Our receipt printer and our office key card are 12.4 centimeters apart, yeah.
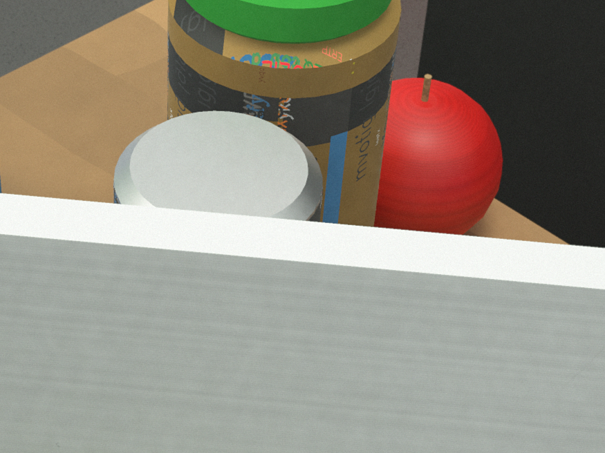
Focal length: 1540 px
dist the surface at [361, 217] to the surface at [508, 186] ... 43.7 centimeters
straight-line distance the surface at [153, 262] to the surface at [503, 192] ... 61.4 centimeters
